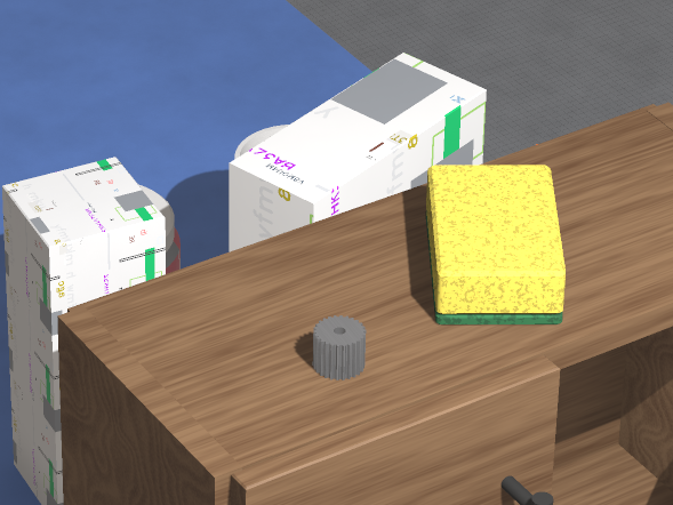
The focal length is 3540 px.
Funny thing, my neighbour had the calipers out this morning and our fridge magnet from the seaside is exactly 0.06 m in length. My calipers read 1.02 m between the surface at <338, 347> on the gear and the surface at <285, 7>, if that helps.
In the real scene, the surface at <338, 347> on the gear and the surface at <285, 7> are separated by 1.02 m, point to point.
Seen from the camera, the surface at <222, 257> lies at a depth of 2.29 m.
